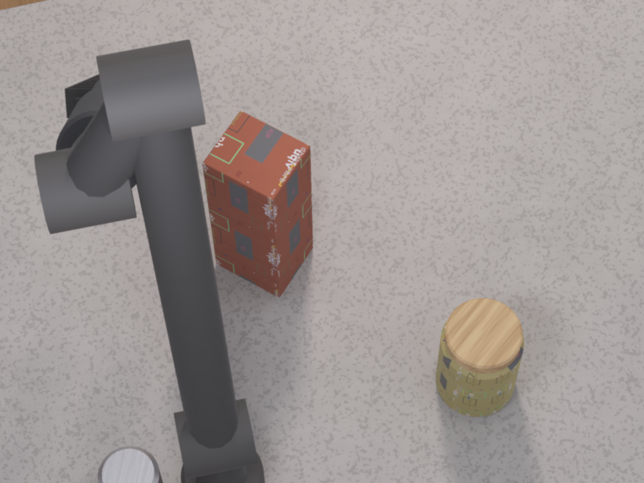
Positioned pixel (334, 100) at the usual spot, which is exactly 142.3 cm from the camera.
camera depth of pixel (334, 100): 142.3 cm
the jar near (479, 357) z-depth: 121.1 cm
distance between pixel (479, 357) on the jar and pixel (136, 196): 33.8 cm
